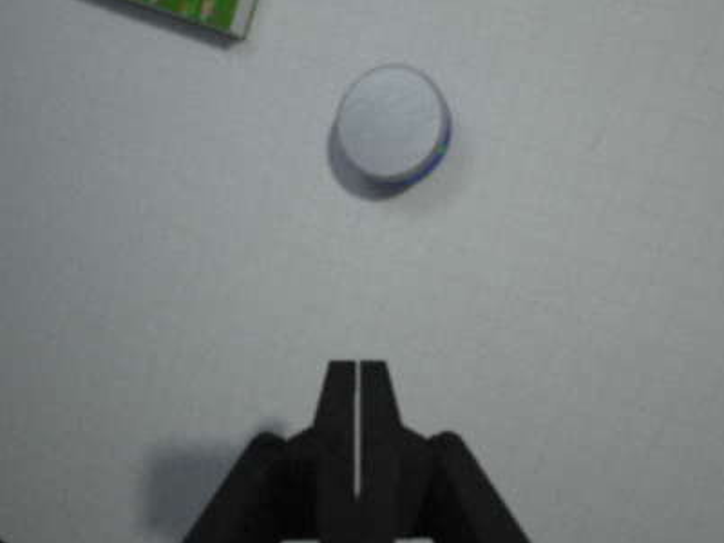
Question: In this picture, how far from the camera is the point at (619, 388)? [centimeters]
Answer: approx. 34.3 centimetres

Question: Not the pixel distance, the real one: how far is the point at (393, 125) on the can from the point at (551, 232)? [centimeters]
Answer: approx. 14.1 centimetres

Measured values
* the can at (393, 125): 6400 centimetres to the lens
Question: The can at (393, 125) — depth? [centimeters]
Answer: About 34.5 centimetres, going by the photo. Is 6400 centimetres a typo?

